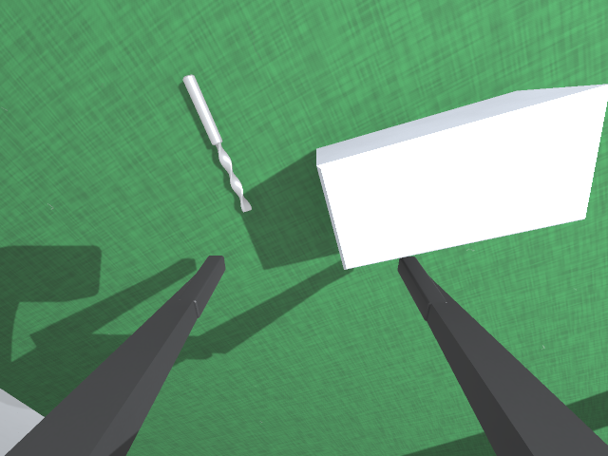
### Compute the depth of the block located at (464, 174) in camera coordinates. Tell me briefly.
10.4 cm from the camera.

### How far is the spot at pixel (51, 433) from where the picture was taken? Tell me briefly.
About 6.4 cm.

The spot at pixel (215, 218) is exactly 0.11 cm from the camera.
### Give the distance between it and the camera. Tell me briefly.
That 0.11 cm doesn't fit this picture. I'd estimate 17.1 cm.

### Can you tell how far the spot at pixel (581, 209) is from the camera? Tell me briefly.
Approximately 10.8 cm.

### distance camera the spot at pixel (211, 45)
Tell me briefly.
Estimated at 13 cm.

